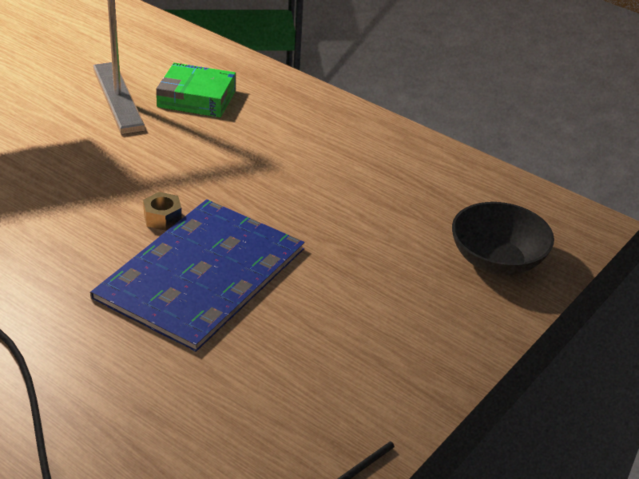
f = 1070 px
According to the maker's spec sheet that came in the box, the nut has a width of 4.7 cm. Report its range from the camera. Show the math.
Physical size = 4.7 cm (from the question)
Opposite edges: (143, 212), (180, 209)
Size in pixels = √((180 − 143)² + (212 − 209)²) = 37 px
Distance = focal length × physical size / size in pixels = 1070 × 4.7 / 37 = 135.9 cm
